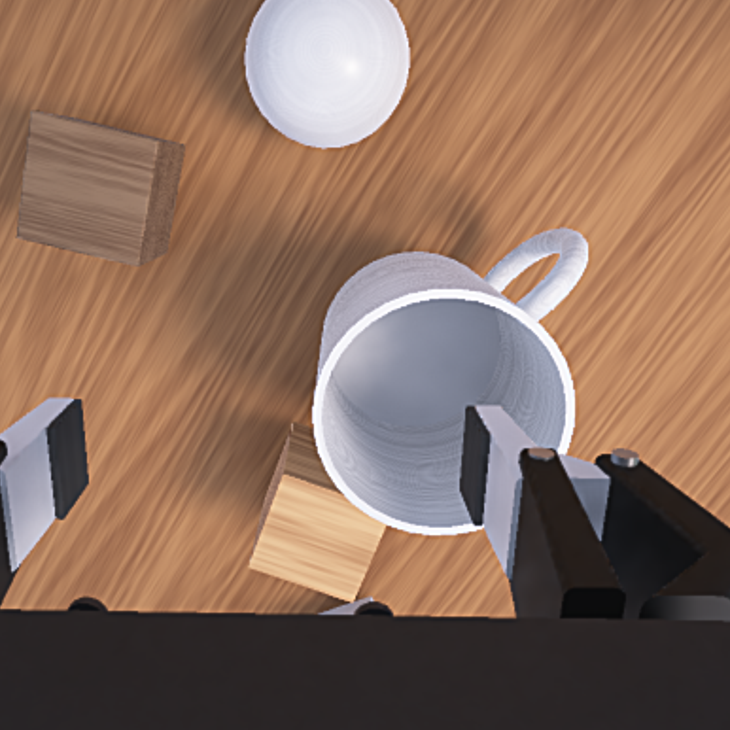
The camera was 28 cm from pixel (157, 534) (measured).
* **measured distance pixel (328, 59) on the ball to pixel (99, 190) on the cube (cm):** 7.8
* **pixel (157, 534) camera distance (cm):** 28
